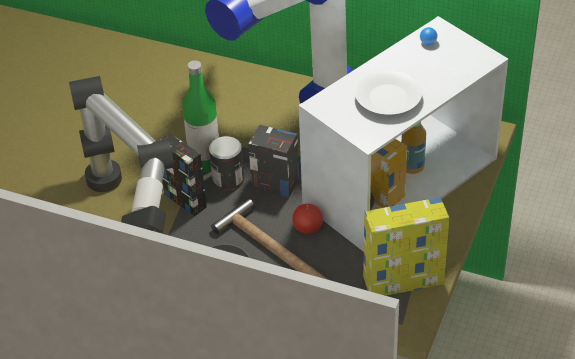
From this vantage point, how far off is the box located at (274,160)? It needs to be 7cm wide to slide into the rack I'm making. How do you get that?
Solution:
Physical span: about 11.0 cm
Edge pixels: (250, 162), (298, 160)
Apparent span = sqrt((298 - 250)^2 + (162 - 160)^2) = 48 px
Focal length: about 1290 px
Depth = focal length * physical span / apparent span = 1290 * 11.0 / 48 = 295.6 cm
